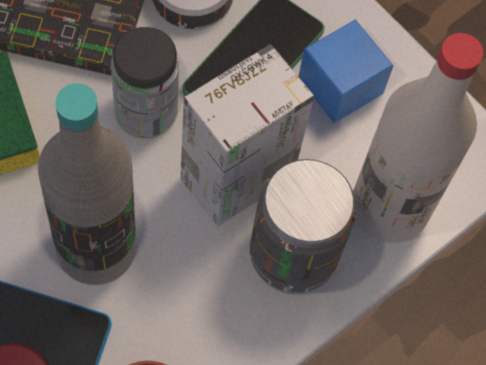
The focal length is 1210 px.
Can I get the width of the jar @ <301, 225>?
8.1 cm

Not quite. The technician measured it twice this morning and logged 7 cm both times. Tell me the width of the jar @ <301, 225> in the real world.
7 cm

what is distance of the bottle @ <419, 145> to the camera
83.1 cm

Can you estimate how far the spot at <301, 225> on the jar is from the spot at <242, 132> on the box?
8.1 cm

